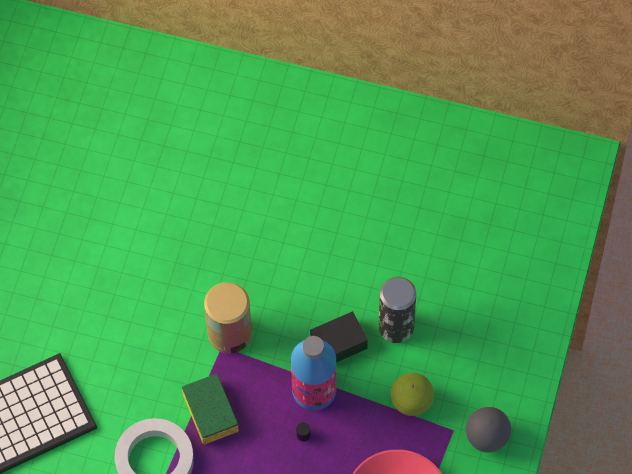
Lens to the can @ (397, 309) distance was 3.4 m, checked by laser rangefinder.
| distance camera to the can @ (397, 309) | 3.4 m |
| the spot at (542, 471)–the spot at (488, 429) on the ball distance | 0.9 m |
